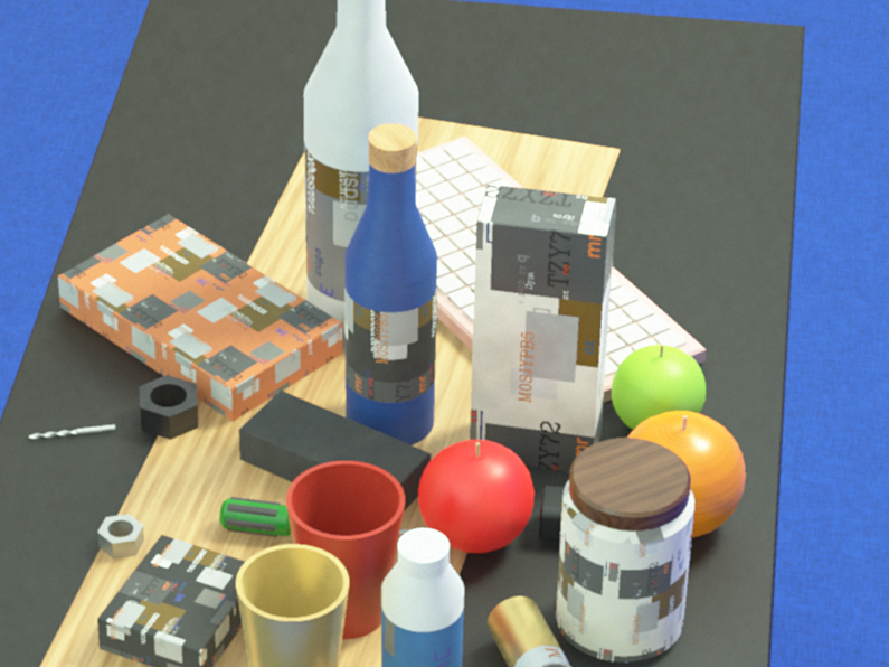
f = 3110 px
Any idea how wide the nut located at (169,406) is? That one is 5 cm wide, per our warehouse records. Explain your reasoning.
True size ≈ 5.0 cm (as stated)
Answer: 5.0 cm
